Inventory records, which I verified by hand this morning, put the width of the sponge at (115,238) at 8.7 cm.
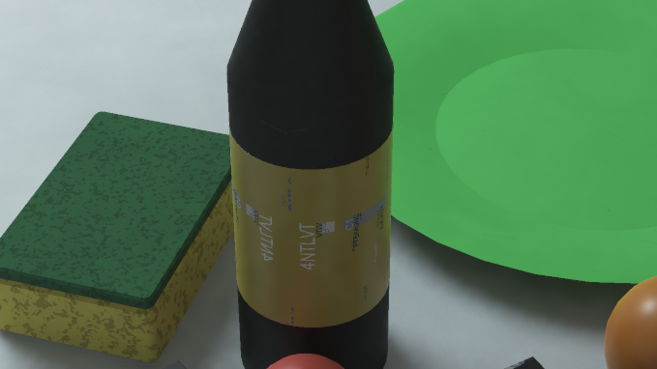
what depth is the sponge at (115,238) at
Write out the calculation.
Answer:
Physical span = 8.7 cm (given)
Opposite edges: (20, 211), (219, 255)
Apparent span = √((219 − 20)² + (255 − 211)²) = 204 px
Focal length ≈ 1610 px
Depth = focal length × physical span / apparent span = 1610 × 8.7 / 204 = 68.7 cm
